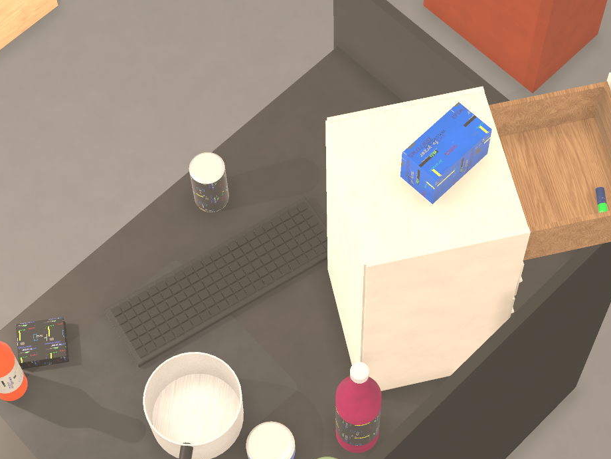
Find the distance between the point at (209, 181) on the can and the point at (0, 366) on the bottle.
The distance is about 50cm.
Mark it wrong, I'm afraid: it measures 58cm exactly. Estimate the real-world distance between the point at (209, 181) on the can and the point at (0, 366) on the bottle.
58cm
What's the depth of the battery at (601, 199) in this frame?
267cm from the camera.
